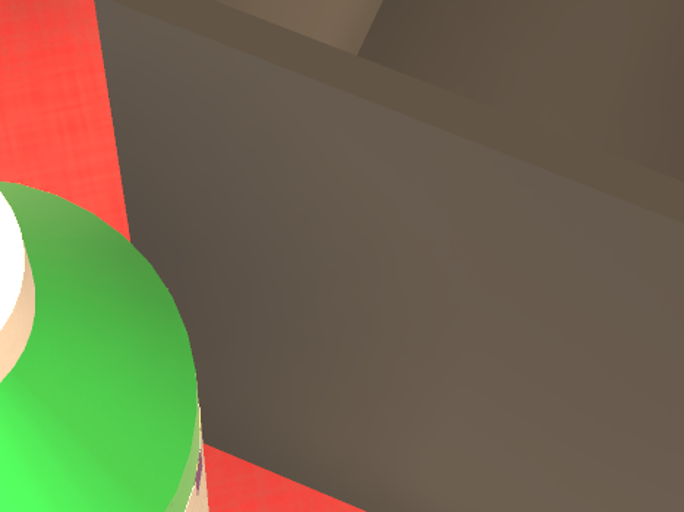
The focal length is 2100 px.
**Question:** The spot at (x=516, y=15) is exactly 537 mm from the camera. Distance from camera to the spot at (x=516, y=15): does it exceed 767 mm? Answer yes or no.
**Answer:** No

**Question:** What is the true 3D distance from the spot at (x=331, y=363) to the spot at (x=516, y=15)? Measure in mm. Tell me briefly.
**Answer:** The distance from the spot at (x=331, y=363) to the spot at (x=516, y=15) is 160 mm.

